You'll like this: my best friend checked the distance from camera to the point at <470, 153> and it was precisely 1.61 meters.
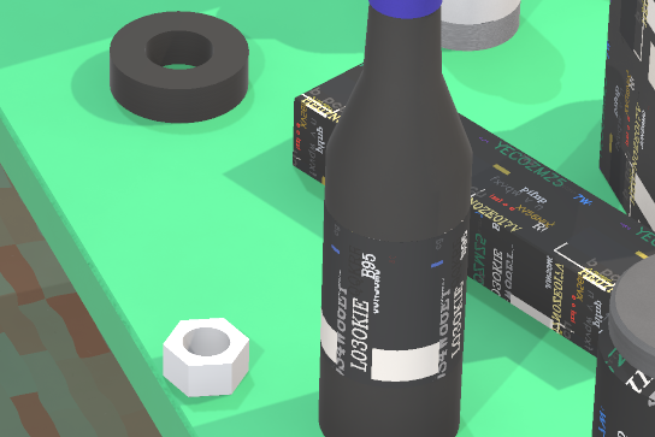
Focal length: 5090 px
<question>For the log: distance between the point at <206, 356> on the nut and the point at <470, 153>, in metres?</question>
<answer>0.13 meters</answer>
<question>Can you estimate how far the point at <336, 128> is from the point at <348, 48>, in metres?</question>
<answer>0.25 meters</answer>
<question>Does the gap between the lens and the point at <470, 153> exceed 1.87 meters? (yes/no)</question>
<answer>no</answer>
